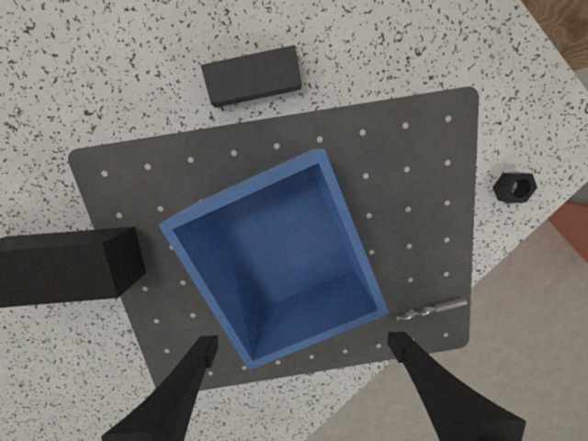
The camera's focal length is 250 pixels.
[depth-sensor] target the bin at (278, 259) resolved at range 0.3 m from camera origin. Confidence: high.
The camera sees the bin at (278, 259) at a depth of 0.3 m.
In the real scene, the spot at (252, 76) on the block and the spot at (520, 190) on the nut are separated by 0.32 m, point to point.
